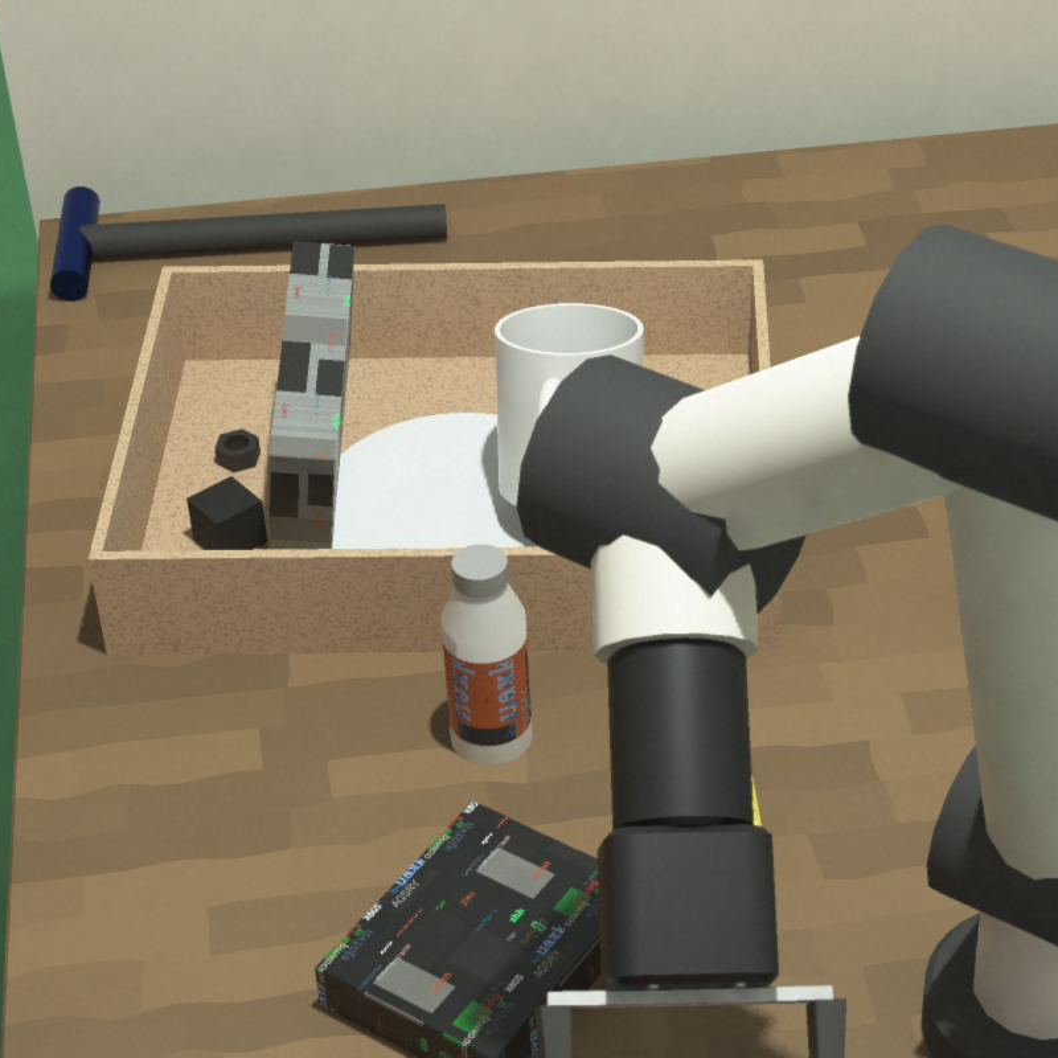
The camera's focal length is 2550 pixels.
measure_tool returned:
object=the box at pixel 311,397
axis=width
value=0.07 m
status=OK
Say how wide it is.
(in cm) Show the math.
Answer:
Physical span = 7.0 cm, as given
So the width is 7.0 cm.
